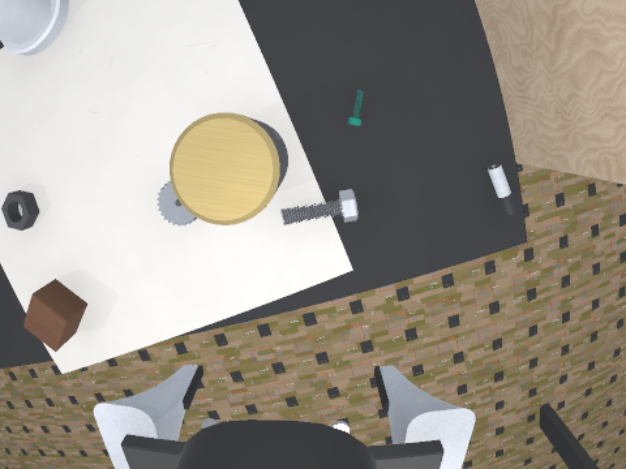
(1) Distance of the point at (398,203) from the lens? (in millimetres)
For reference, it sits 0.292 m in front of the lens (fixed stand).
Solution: 292mm
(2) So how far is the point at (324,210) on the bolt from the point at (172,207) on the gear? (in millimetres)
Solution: 113mm
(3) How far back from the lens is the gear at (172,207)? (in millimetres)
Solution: 280mm
